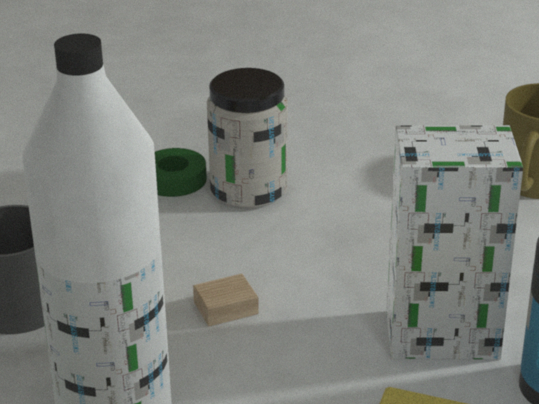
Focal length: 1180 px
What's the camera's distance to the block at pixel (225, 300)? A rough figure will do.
100 cm

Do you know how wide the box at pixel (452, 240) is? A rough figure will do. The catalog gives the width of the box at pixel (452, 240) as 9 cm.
9 cm

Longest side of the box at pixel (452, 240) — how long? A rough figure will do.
18 cm

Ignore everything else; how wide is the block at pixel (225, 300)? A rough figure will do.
5 cm

